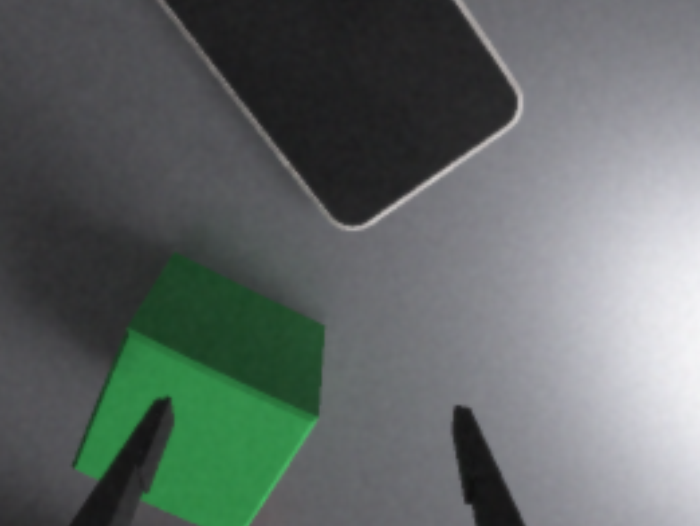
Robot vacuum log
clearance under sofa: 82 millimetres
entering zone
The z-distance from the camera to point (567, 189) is 208 millimetres.
